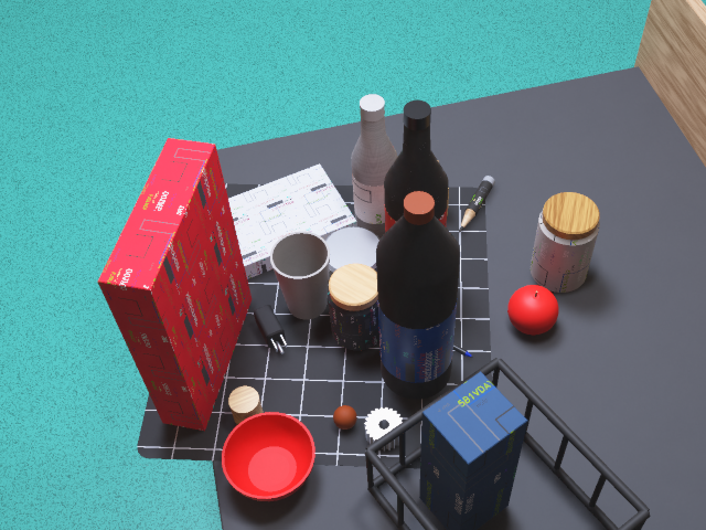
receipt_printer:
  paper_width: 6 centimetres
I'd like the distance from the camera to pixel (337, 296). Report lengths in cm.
106 centimetres.

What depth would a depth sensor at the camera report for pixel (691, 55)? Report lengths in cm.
127 centimetres.

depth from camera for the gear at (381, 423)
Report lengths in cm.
105 centimetres.

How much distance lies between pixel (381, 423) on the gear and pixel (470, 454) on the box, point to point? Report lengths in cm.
24 centimetres.

